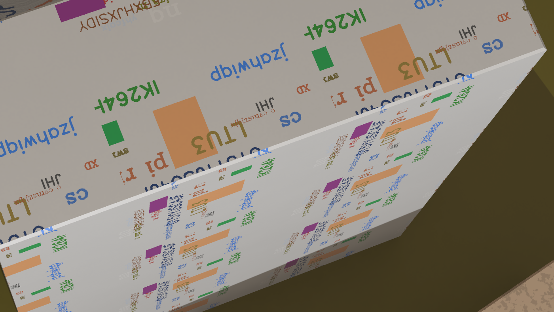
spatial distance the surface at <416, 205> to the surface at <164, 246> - 5.5 inches.
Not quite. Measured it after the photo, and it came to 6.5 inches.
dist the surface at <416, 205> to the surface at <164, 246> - 6.5 inches.
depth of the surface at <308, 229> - 24.6 inches.
